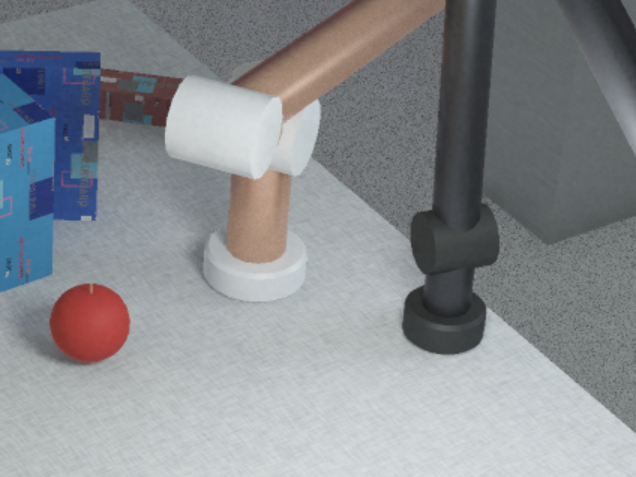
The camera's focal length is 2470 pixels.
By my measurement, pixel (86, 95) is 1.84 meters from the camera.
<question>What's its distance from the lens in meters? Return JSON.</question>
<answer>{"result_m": 1.84}</answer>
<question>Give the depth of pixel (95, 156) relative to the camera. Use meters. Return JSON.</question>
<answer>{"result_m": 1.87}</answer>
